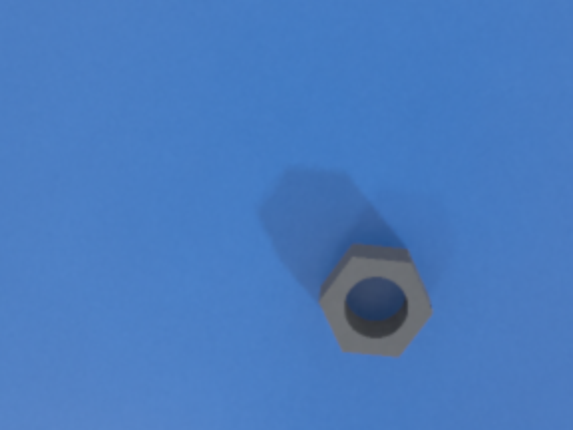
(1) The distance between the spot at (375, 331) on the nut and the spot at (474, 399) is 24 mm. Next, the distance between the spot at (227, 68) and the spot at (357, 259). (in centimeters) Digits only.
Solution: 3.9
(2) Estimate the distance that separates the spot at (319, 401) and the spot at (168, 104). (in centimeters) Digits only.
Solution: 5.9
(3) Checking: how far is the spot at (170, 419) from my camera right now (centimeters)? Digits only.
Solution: 19.2
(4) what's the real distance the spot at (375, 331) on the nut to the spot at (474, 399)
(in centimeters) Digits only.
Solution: 2.4
